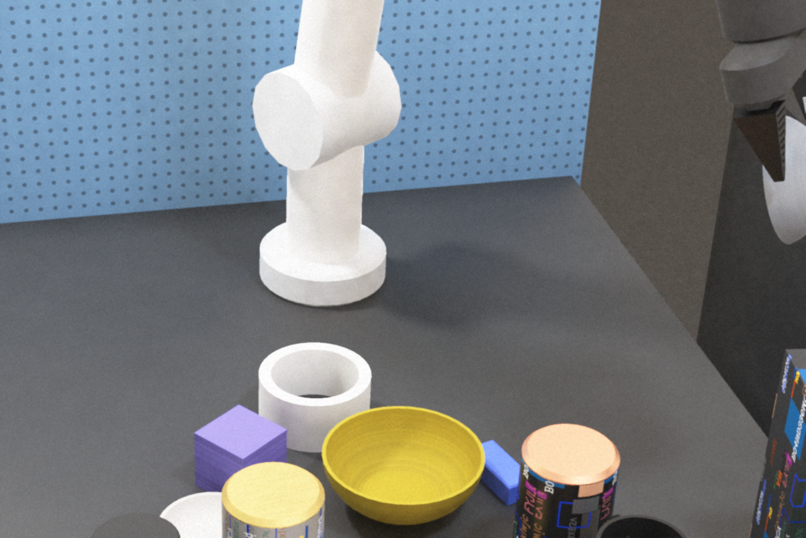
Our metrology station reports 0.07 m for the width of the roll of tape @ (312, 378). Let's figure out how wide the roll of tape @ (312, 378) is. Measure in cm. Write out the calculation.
Real size = 7.0 cm (given)
No estimate is needed, so the answer is 7.0 cm.
